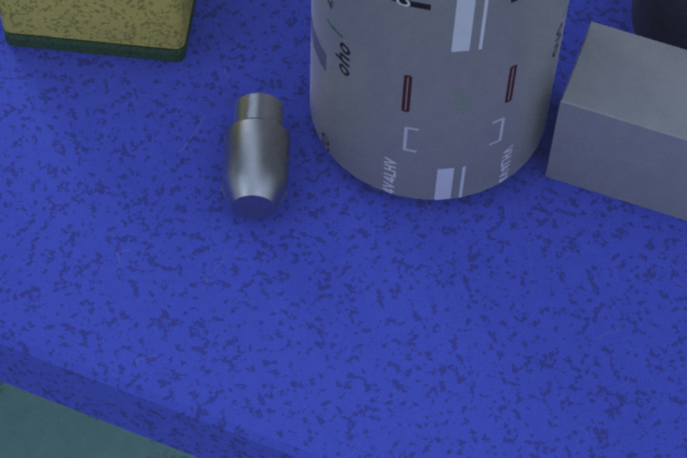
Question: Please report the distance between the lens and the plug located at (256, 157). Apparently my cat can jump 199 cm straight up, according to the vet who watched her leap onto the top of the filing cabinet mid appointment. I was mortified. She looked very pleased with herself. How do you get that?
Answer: Physical span ≈ 2.0 cm
Opposite edges: (223, 153), (289, 157)
Span in the image = √((289 - 223)² + (157 - 153)²) = 66 px
Focal length ≈ 1930 px
Depth = focal length · physical span / span in the image = 1930 · 2.0 / 66 = 58.5 cm
